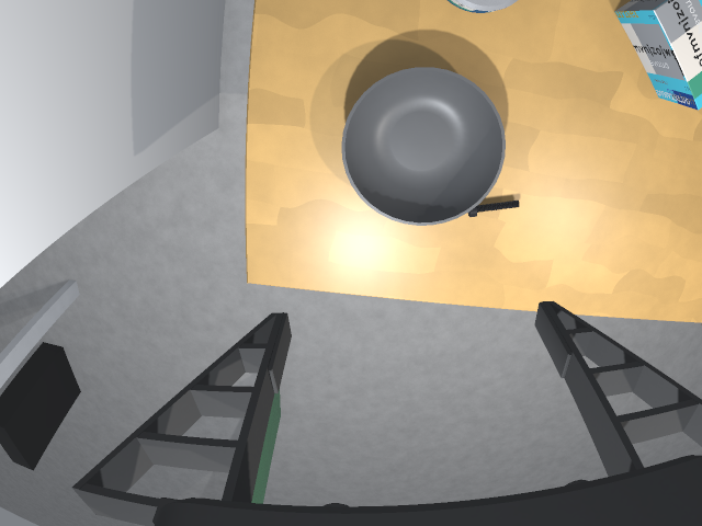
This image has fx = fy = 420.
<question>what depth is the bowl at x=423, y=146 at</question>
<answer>0.394 m</answer>
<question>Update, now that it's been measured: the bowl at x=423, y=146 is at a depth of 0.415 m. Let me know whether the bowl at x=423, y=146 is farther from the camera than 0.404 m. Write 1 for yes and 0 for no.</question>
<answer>1</answer>
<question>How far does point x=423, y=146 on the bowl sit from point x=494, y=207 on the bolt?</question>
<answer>0.101 m</answer>
